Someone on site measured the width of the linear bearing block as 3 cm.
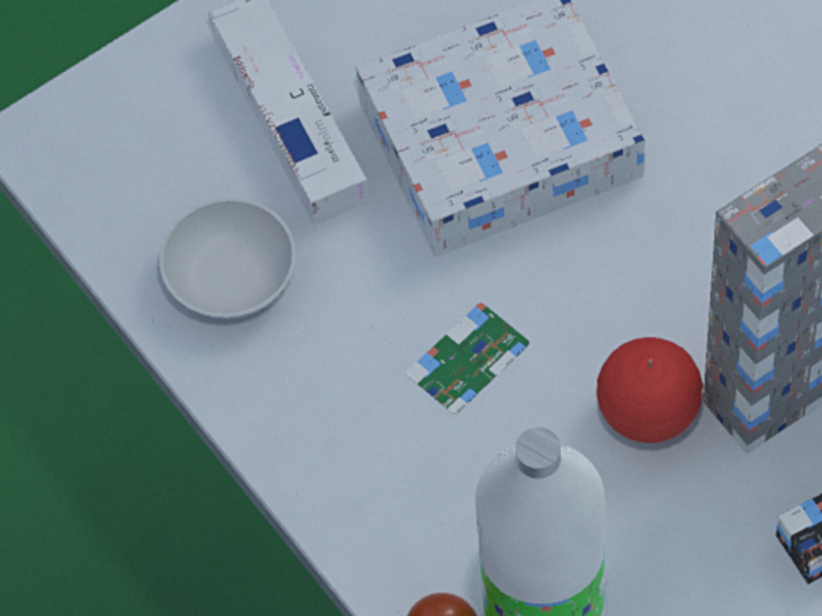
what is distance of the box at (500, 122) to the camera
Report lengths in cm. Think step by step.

Actual size ≈ 18.8 cm
Edge pixels: (389, 164), (611, 78)
Size in pixels = sqrt((611 - 389)^2 + (164 - 78)^2) = 238 px
Focal length ≈ 3180 px
Depth = focal length * actual size / size in pixels = 3180 * 18.8 / 238 = 251.2 cm
